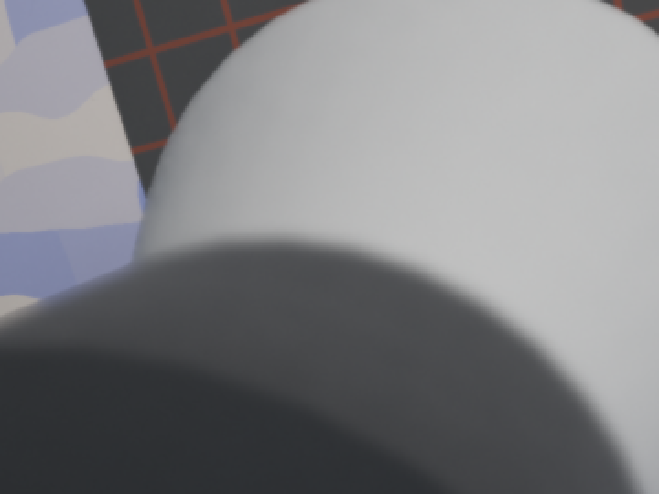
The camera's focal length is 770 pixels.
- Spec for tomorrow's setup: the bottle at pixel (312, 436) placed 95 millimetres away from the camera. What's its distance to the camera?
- 16 millimetres
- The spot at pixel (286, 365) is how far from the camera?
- 18 millimetres
